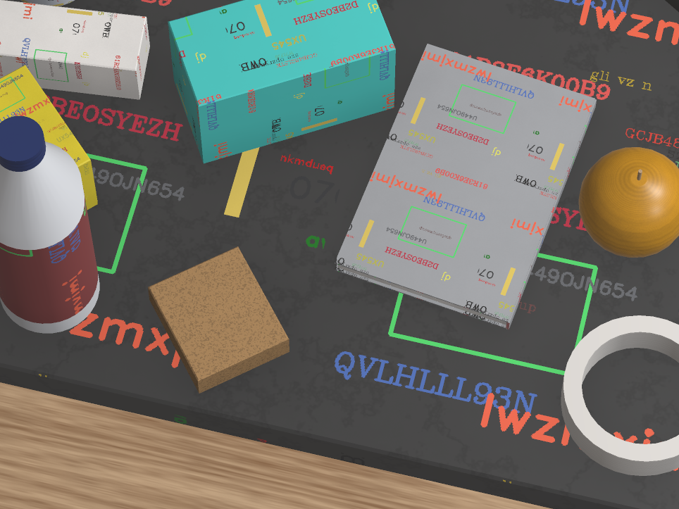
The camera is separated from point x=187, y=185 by 1.9 meters.
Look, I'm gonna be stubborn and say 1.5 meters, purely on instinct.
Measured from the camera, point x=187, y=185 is 1.9 meters away.
